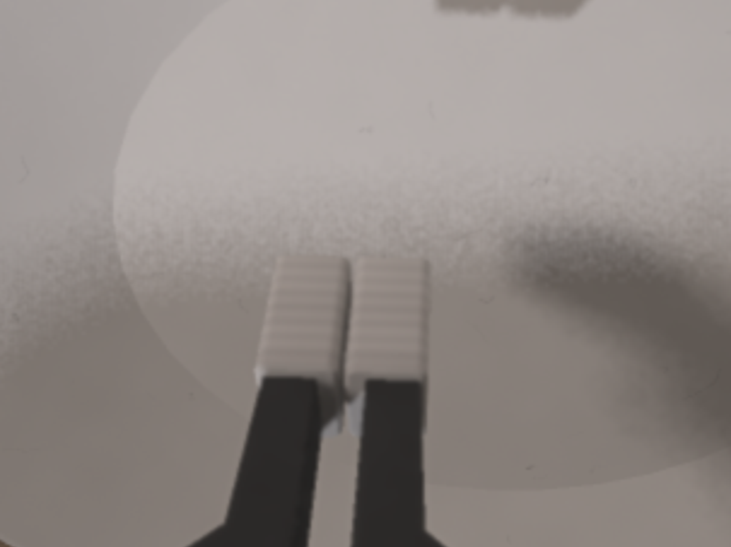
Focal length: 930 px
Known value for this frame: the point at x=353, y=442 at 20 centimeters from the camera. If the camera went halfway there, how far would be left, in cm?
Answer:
10 centimeters
